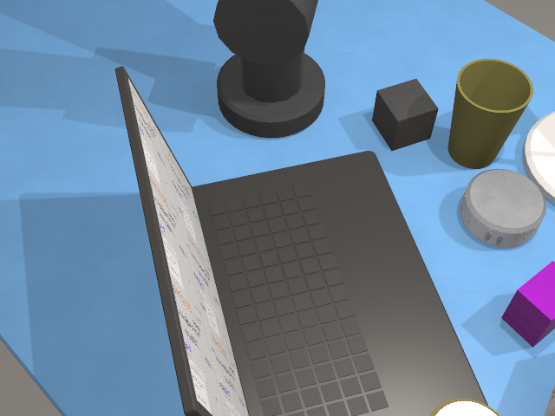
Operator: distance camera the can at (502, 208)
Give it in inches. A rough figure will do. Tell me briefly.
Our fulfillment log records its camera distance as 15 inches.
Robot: You said it's 15 inches.
